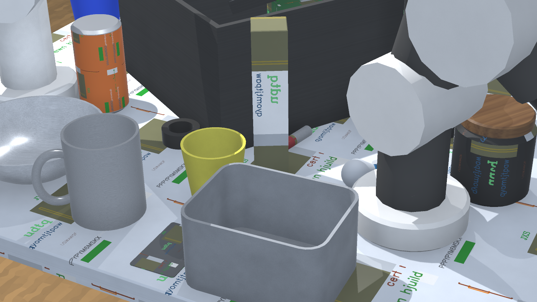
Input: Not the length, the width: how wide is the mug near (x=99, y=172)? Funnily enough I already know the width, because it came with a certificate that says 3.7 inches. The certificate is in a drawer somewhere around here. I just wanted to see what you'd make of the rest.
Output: 3.7 inches
